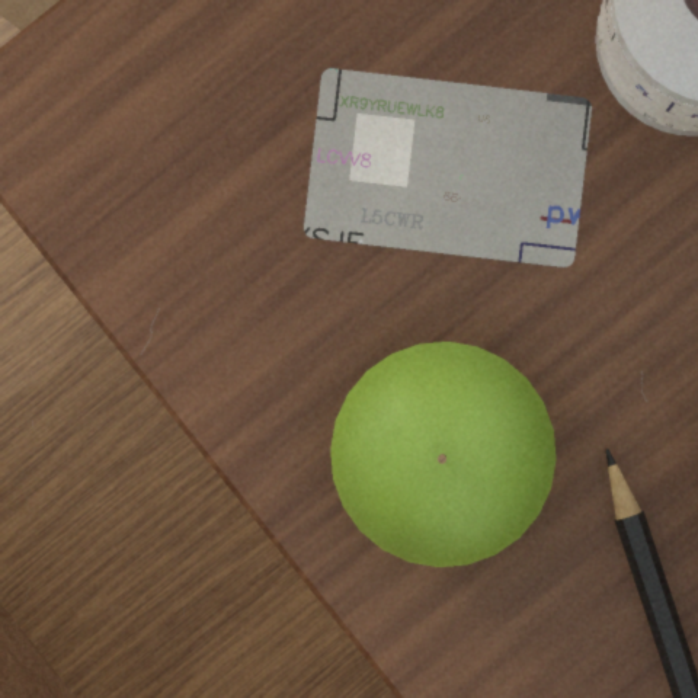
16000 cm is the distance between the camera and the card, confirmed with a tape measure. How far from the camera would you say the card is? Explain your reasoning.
16000 cm can't be right, so I'll go by the picture.
Real size ~ 8.5 cm
Edge pixels: (313, 152), (582, 183)
Size in pixels = sqrt((582 - 313)**2 + (183 - 152)**2) = 271 px
Focal length ~ 2290 px
Distance = focal length * real size / size in pixels = 2290 * 8.5 / 271 = 71.8 cm
